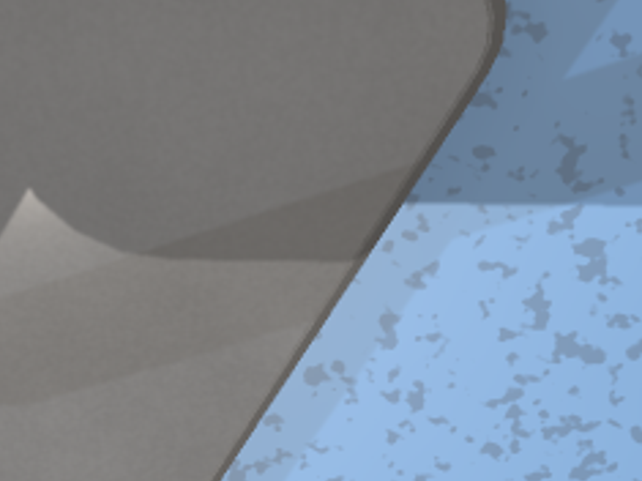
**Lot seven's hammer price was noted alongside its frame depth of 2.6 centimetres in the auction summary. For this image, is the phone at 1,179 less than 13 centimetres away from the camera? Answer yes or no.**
yes

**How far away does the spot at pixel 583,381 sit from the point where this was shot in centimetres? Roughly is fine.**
About 12 centimetres from the camera.

